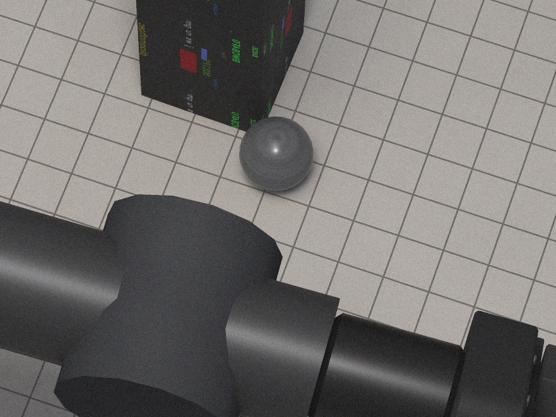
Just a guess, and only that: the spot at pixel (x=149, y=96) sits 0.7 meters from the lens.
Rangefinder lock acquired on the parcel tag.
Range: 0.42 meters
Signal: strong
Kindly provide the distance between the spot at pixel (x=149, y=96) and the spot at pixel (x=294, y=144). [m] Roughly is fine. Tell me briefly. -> Straight line: 0.1 meters.
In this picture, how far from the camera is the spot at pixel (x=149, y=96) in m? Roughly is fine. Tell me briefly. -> It's about 1.6 meters away.
